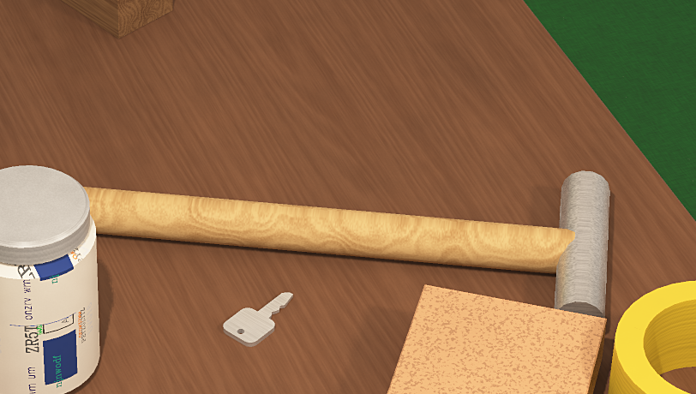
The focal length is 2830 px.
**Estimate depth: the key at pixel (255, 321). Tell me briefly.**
Somewhere near 1.5 metres.

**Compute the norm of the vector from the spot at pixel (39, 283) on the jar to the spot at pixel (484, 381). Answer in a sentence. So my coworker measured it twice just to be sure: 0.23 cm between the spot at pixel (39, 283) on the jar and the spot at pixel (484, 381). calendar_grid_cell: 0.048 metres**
It looks closer to 0.23 metres, so I'd double-check that 0.23 cm.

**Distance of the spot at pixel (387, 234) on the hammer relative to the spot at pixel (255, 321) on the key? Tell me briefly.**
Around 0.09 metres, point to point.

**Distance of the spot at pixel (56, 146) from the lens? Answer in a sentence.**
That's 1.61 metres.

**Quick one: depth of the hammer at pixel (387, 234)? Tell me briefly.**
Looks like 1.53 metres.

